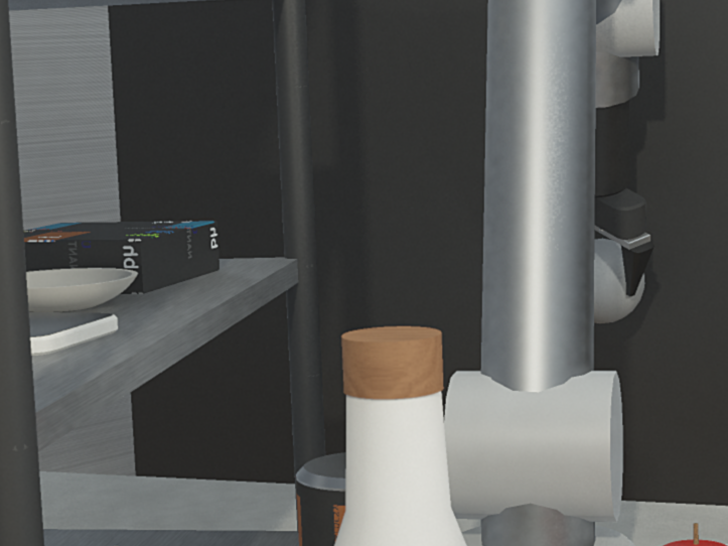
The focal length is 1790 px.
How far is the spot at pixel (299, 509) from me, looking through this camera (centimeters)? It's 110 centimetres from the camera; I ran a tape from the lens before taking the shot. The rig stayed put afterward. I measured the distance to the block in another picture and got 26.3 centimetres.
110
